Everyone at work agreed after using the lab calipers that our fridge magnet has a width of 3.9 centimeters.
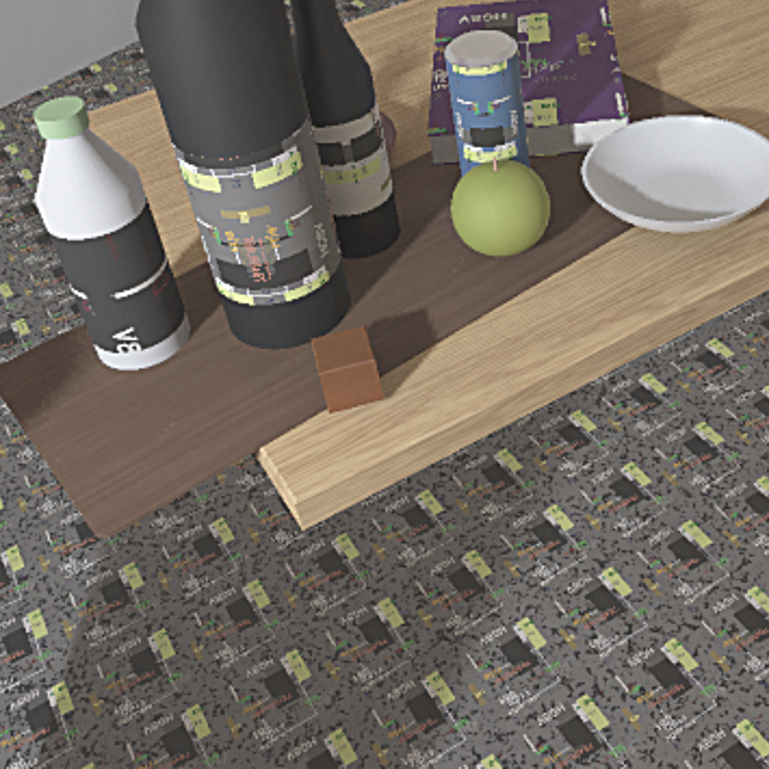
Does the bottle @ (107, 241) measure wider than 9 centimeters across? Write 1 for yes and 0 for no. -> 0
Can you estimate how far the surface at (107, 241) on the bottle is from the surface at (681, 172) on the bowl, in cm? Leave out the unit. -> 43.3
